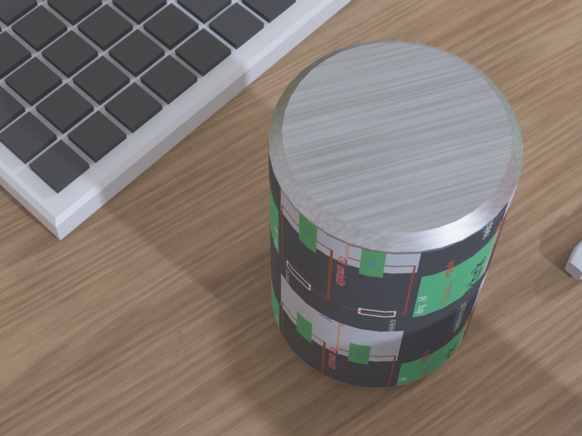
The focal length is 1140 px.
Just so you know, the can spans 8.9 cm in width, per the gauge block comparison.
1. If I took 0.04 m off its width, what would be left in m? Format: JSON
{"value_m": 0.049}
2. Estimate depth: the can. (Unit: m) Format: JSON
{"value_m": 0.386}
